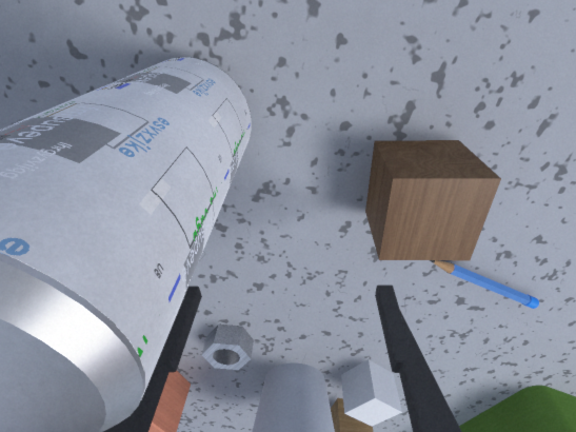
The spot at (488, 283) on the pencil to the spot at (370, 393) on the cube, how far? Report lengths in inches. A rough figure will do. about 5 inches
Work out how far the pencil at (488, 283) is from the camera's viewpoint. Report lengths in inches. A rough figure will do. about 8 inches
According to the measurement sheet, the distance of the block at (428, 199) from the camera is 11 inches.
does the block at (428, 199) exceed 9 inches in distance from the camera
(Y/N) Y
